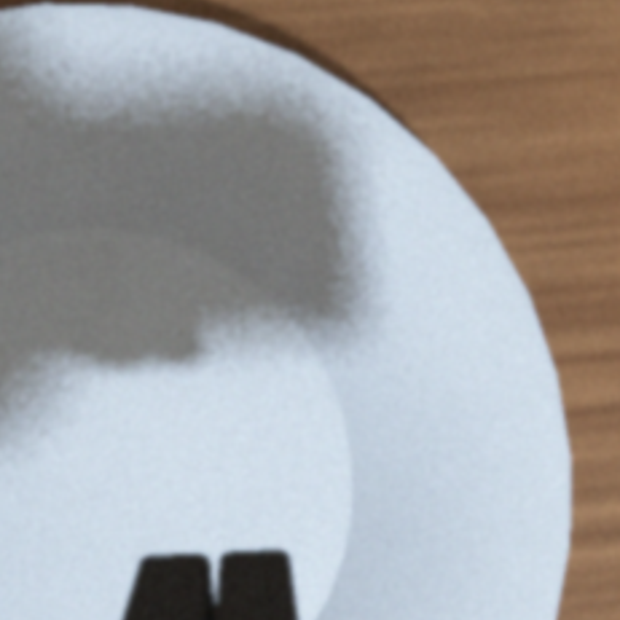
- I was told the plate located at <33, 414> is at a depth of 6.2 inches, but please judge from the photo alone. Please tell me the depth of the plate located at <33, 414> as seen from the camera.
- 6.5 inches
